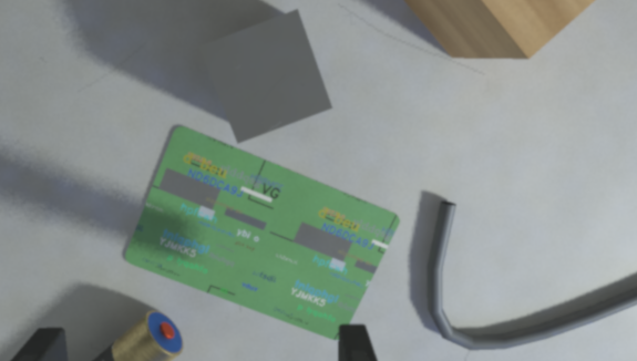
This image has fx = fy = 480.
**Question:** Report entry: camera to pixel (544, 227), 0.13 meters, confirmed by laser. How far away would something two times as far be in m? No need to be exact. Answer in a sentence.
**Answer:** It works out to 0.26 meters.

